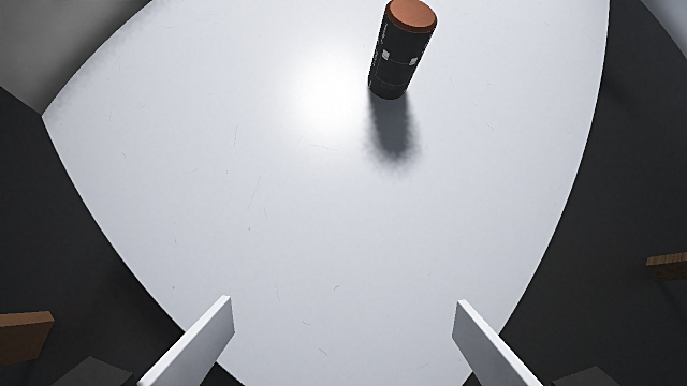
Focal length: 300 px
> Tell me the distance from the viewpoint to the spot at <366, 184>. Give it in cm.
About 34 cm.
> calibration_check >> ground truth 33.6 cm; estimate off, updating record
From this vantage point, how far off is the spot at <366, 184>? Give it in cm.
Based on your figure, 33.6 cm.
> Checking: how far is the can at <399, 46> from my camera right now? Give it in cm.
It's 26.3 cm away.
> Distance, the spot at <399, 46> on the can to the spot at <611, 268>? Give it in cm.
It comes to 146 cm.
